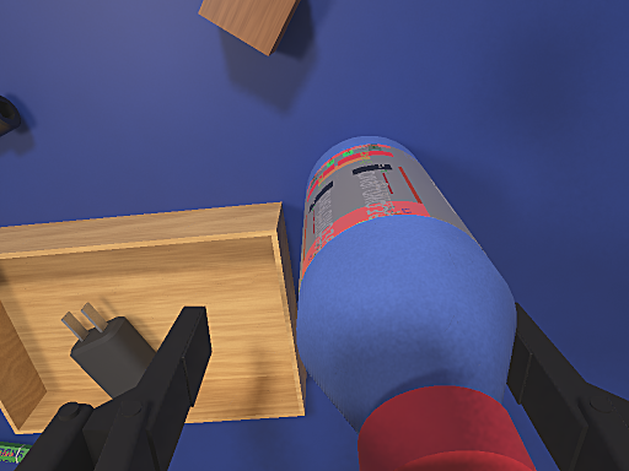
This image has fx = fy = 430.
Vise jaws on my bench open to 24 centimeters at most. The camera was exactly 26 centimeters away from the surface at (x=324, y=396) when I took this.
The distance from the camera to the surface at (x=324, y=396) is 26 centimeters.
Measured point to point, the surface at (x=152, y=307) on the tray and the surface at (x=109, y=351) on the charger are 2.9 centimeters apart.
